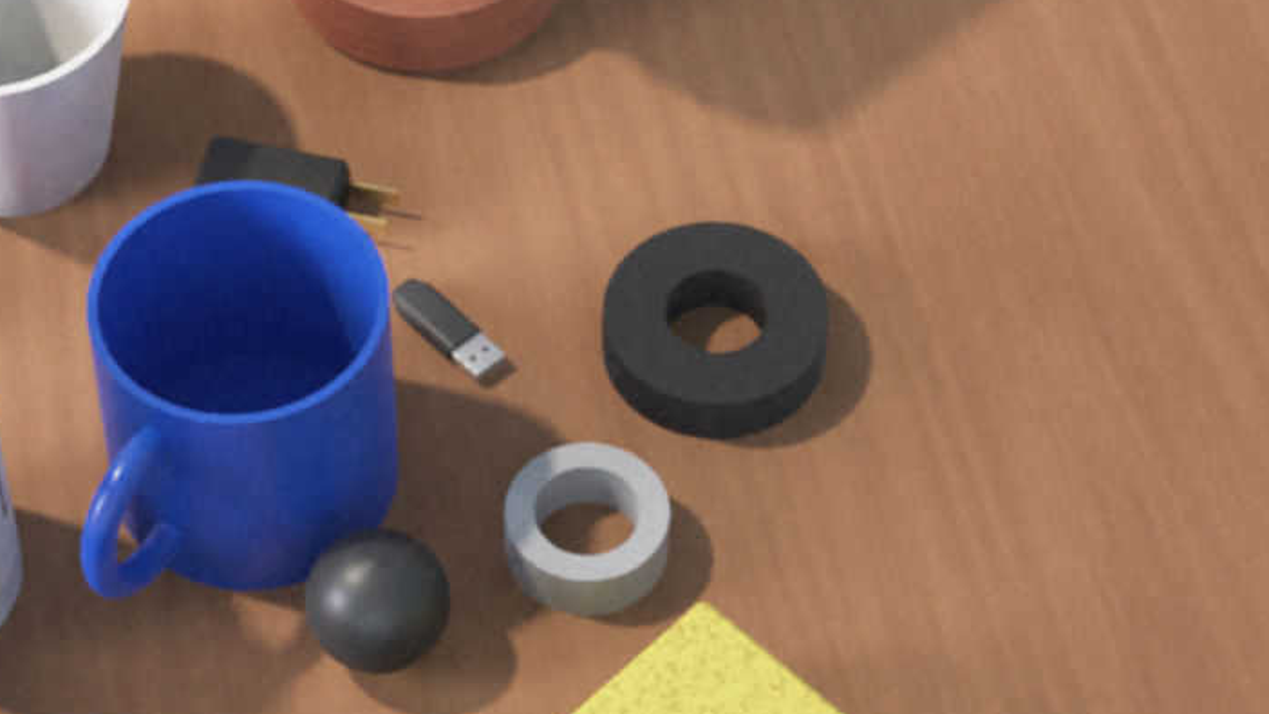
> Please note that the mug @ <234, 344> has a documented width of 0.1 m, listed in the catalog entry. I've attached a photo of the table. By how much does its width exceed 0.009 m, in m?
0.091 m
